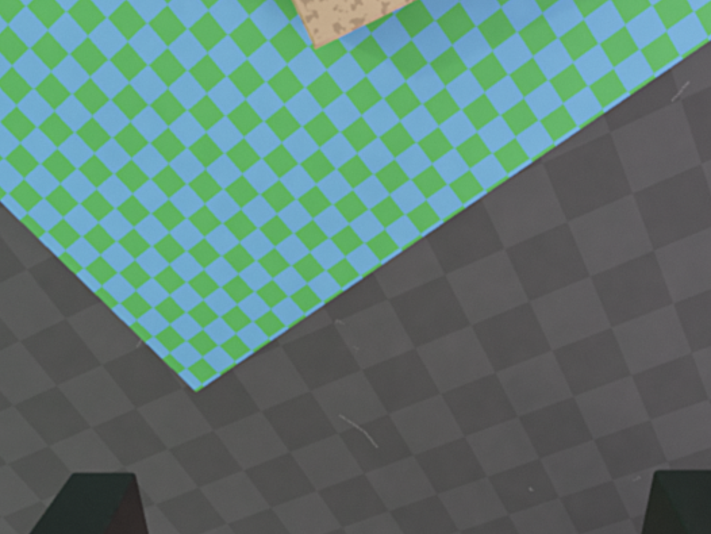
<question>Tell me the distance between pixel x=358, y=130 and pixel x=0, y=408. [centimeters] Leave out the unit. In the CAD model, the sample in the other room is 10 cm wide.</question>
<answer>17.2</answer>
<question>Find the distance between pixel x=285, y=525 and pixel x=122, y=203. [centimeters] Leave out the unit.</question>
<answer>14.2</answer>
